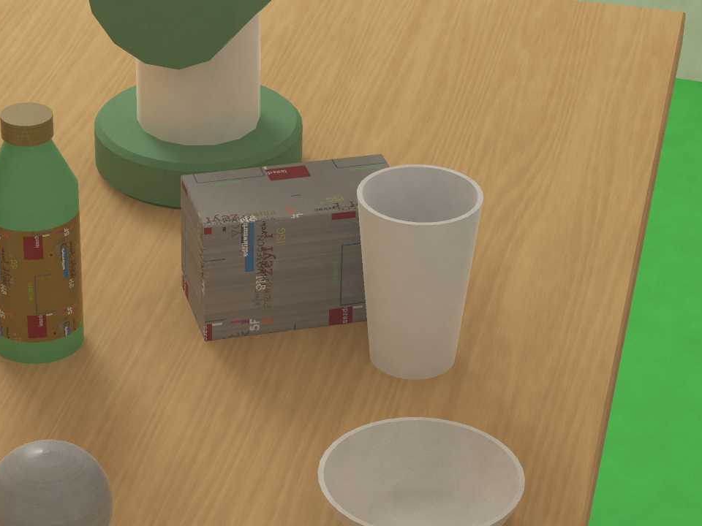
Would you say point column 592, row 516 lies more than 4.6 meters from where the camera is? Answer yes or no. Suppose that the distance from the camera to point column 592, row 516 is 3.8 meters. no
